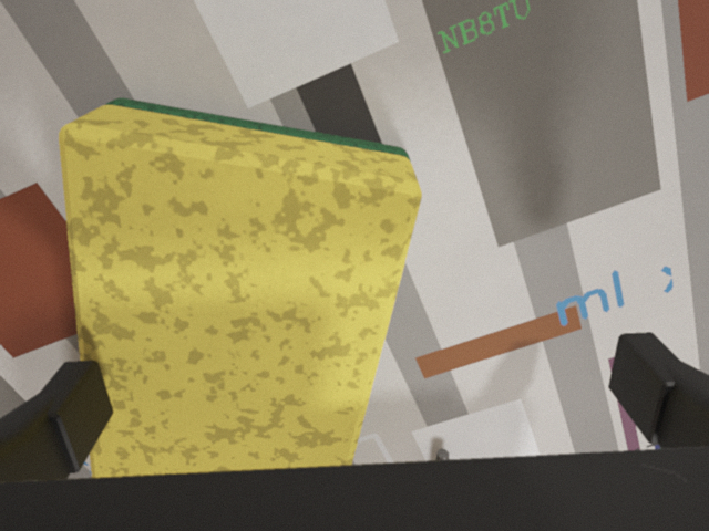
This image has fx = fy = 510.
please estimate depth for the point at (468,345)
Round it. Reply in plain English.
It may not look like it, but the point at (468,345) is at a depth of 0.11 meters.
The depth is 0.11 meters.

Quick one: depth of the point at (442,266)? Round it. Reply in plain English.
The camera is 0.1 meters from the point at (442,266).

